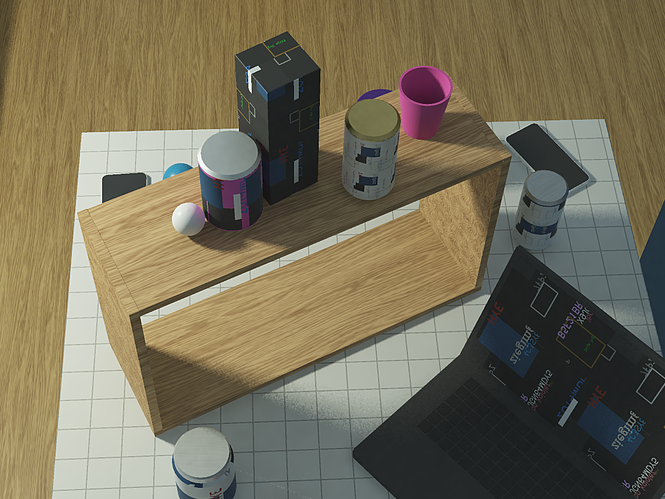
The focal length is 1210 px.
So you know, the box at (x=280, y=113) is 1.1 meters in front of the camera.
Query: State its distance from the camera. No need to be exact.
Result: 1.1 meters.
